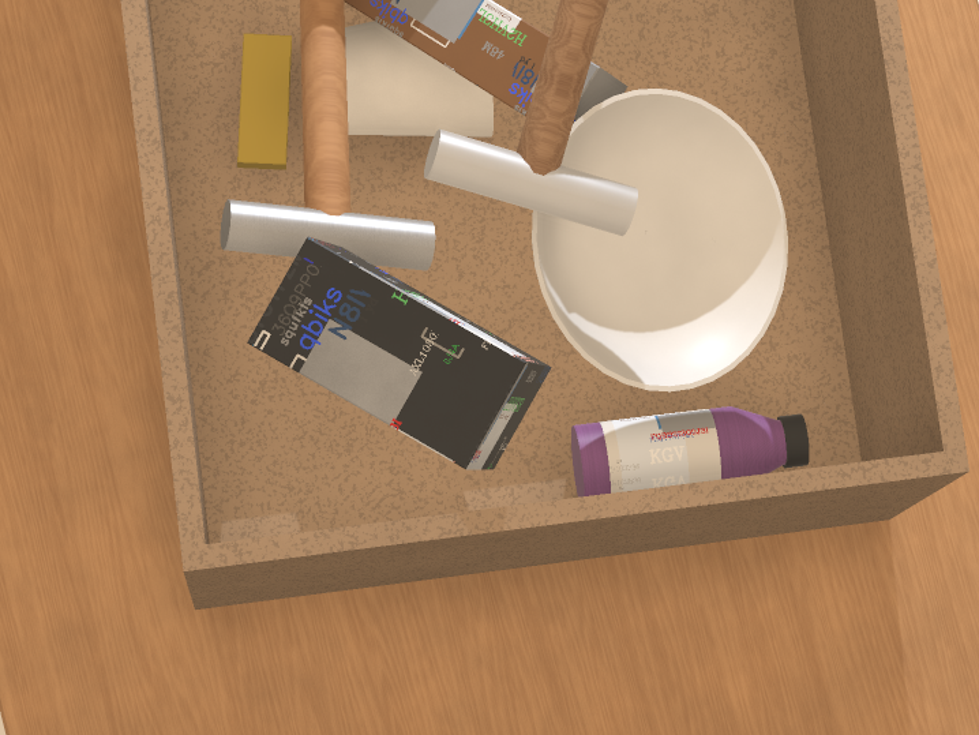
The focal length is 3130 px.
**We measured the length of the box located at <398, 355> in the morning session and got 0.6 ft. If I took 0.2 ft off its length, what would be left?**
0.4 ft

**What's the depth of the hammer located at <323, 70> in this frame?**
7.2 ft

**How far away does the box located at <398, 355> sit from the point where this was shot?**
6.7 ft

